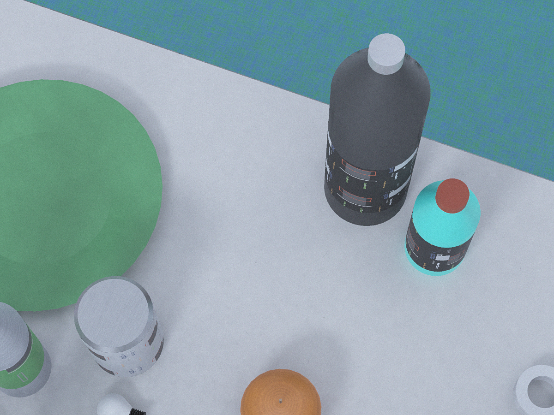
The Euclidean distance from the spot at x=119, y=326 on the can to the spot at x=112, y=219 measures 17.8 centimetres.
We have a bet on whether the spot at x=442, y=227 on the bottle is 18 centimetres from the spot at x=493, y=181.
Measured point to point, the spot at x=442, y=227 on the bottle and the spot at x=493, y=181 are 17 centimetres apart.
